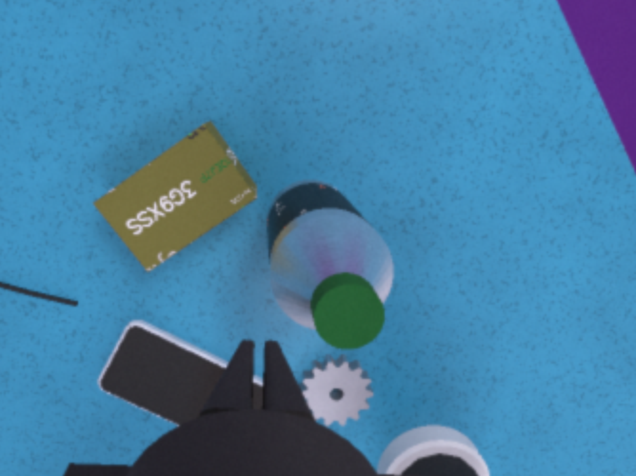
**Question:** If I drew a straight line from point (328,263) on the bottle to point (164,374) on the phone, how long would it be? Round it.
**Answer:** About 22 centimeters.

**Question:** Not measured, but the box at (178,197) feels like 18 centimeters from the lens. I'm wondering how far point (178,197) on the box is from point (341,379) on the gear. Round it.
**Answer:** 20 centimeters

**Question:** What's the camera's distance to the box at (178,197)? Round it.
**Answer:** It's roughly 28 centimeters from the lens.

